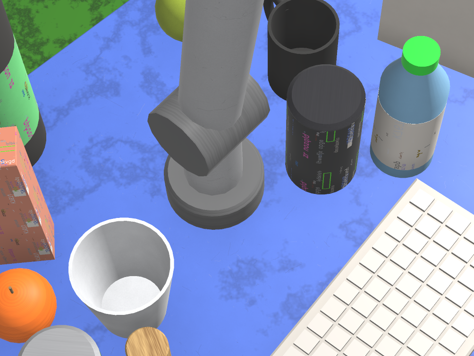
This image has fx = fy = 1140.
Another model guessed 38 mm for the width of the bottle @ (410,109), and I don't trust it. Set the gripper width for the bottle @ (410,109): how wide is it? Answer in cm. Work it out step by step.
Depth ≈ 96.9 cm
Opposite edges: (377, 100), (443, 113)
Apparent size = √((443 - 377)² + (113 - 100)²) = 67 px
True size = depth × apparent size / focal length = 96.9 × 67 / 1140 = 5.7 cm
